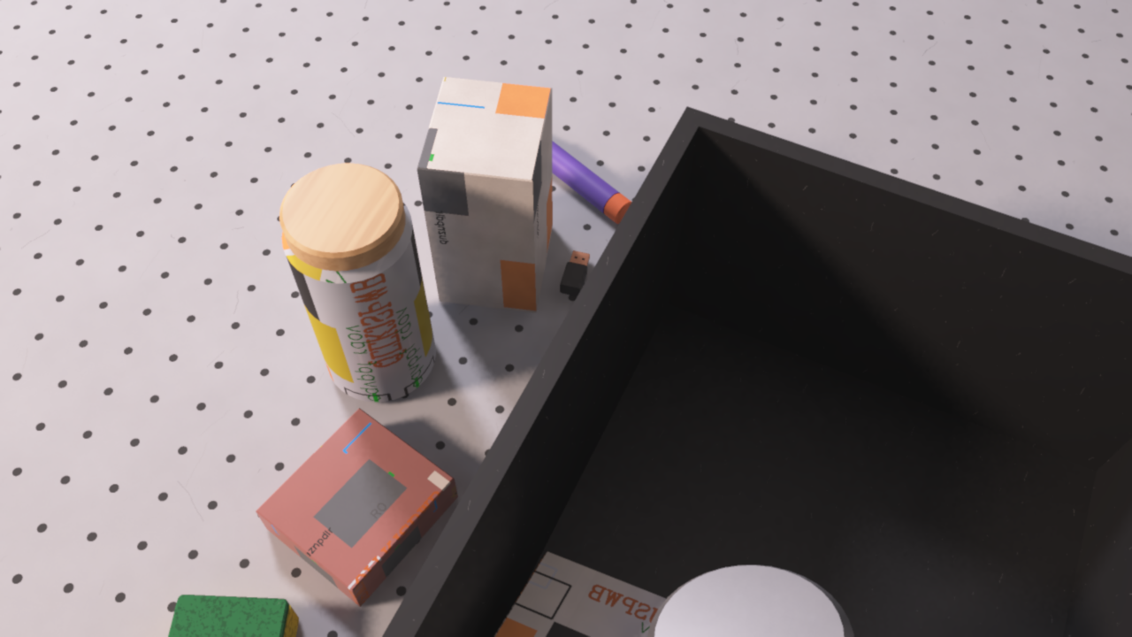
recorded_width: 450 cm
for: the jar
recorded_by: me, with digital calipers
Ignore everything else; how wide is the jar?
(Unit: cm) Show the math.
450 cm can't be right, so I'll go by the picture.
Distance from the camera ≈ 54.6 cm
Edges: (303, 303), (418, 261)
Apparent size = √((418 - 303)² + (303 - 261)²) = 122 px
Focal length ≈ 1010 px
True size = distance from the camera · apparent size / focal length = 54.6 · 122 / 1010 = 6.6 cm
